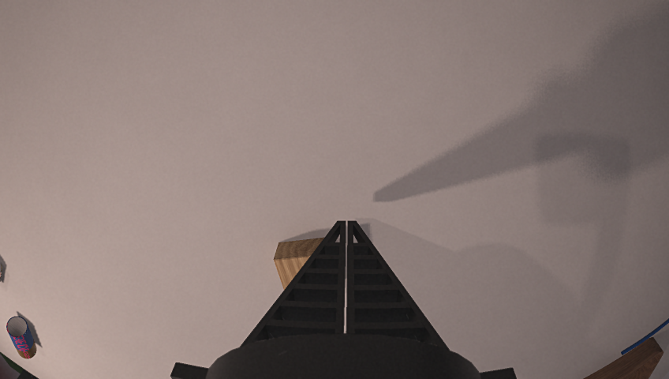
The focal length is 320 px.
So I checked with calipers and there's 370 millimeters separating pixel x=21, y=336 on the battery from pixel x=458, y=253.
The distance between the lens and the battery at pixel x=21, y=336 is 178 millimeters.
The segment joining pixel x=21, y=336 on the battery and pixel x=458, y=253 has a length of 370 millimeters.
